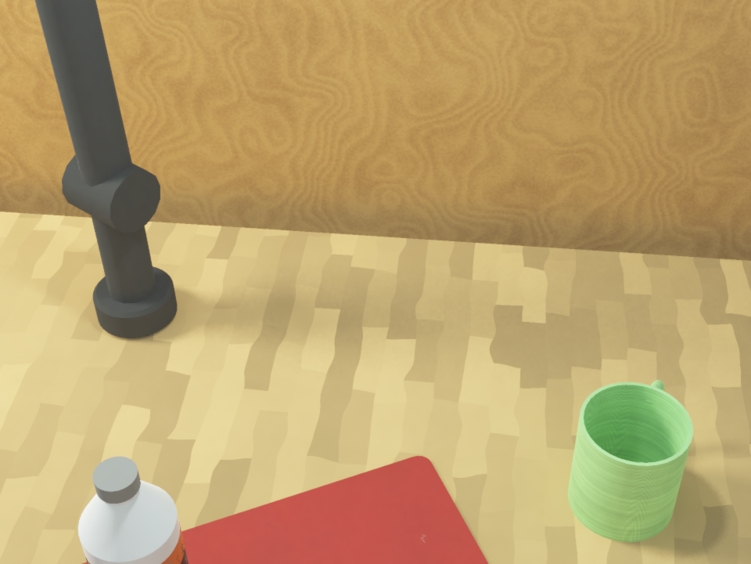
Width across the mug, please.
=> 8.5 centimeters
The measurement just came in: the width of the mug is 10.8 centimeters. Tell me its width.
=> 10.8 centimeters
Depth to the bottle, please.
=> 93.9 centimeters
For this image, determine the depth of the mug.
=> 118.1 centimeters
